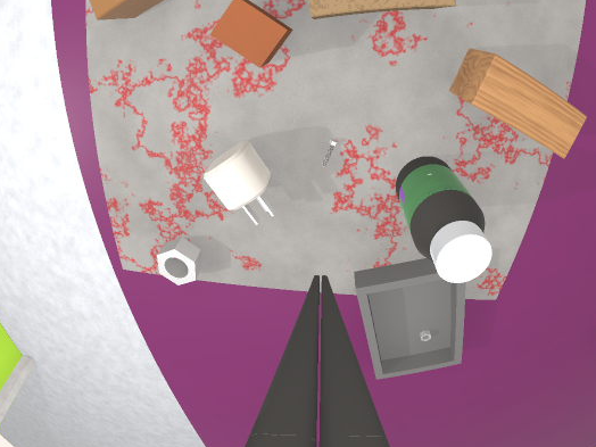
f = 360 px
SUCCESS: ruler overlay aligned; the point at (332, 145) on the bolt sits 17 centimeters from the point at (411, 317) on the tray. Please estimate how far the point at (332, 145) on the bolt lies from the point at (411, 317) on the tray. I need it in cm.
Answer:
17 centimeters
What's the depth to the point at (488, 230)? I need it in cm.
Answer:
approximately 24.7 centimeters
